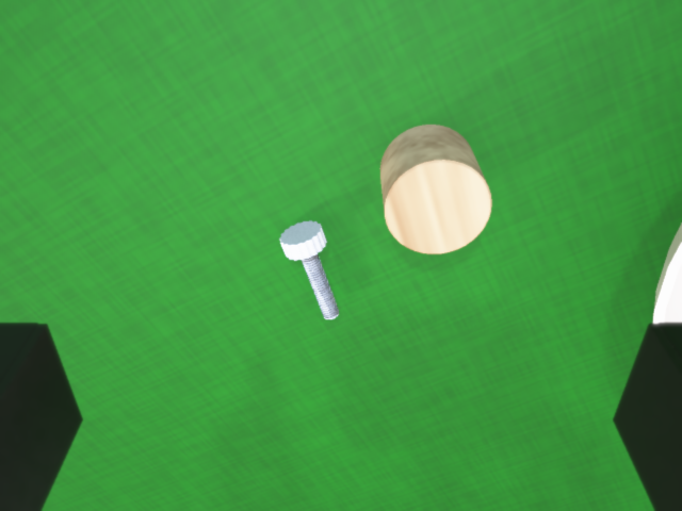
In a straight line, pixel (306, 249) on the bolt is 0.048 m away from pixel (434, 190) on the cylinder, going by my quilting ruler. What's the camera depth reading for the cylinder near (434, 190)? roughly 0.164 m
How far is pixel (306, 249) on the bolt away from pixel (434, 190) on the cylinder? 0.048 m
